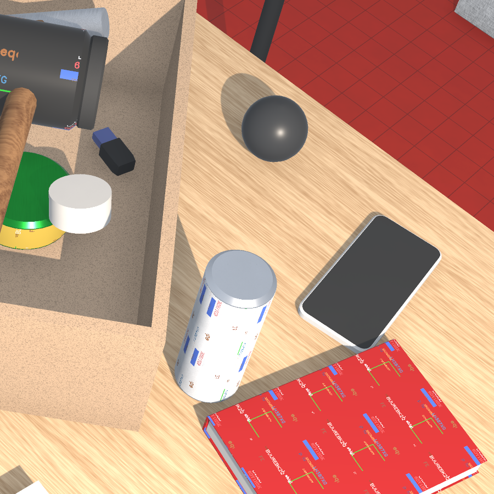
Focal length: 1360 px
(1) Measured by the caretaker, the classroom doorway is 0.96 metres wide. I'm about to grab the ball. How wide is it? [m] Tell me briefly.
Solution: Around 0.059 metres across.
